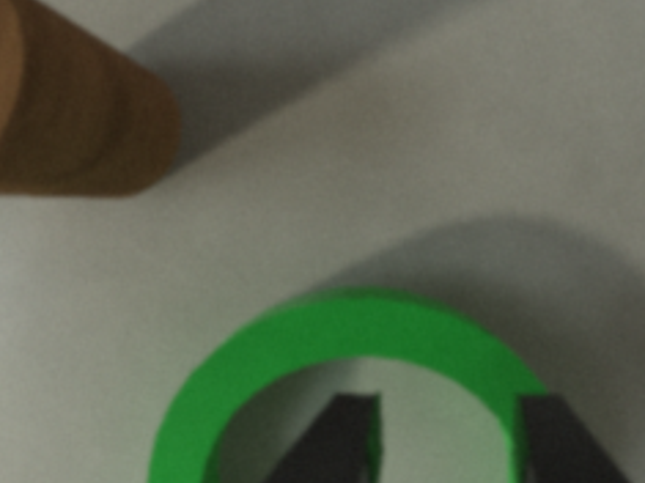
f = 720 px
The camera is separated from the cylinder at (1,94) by 91 millimeters.
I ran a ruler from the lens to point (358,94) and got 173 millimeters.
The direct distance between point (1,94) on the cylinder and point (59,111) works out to 13 millimeters.
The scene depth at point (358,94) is 173 millimeters.
